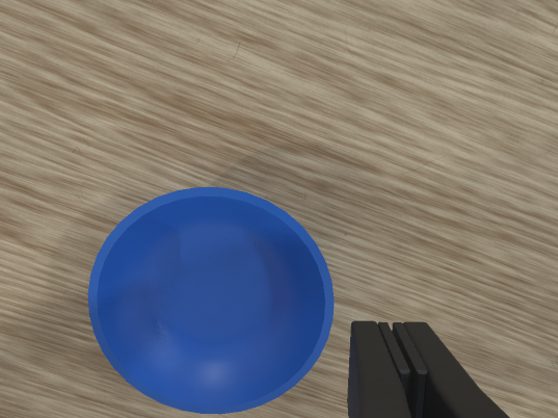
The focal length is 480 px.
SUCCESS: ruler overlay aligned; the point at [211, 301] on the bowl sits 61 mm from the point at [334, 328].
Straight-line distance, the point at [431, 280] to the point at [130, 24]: 176 mm.
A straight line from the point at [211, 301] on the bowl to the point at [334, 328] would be 61 mm long.
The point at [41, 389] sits 234 mm from the camera.
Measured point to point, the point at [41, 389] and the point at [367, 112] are 206 mm apart.
